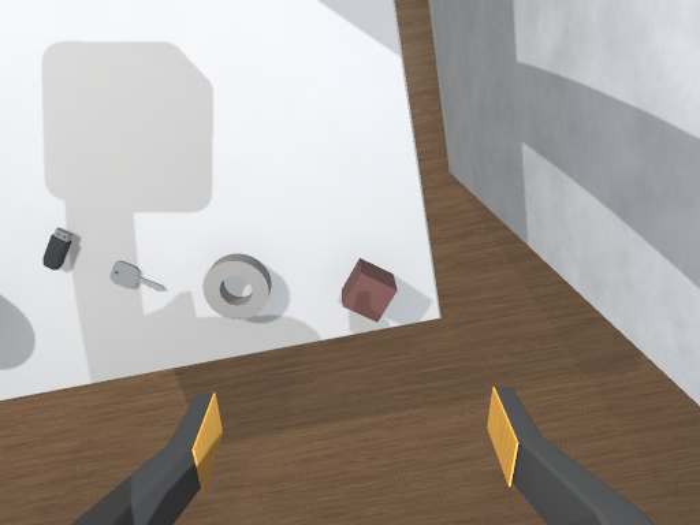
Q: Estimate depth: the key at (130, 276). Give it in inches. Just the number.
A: 18.5
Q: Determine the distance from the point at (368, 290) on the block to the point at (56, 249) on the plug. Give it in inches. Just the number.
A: 11.8
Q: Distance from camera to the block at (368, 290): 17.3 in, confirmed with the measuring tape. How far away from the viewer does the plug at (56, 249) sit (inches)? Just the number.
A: 17.6
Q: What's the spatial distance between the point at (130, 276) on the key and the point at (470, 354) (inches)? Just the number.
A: 40.6
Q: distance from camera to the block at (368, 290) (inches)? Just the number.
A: 17.3
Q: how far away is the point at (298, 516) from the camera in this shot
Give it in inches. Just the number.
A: 60.1
